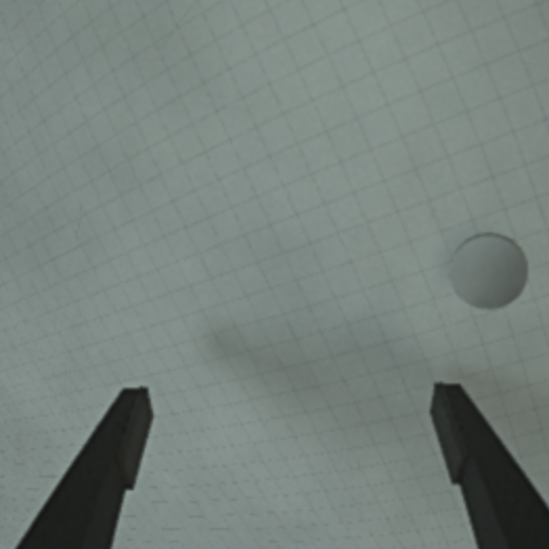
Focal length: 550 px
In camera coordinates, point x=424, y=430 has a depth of 16.2 centimetres.
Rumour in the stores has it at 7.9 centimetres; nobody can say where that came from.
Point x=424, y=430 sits 16.2 centimetres from the camera.
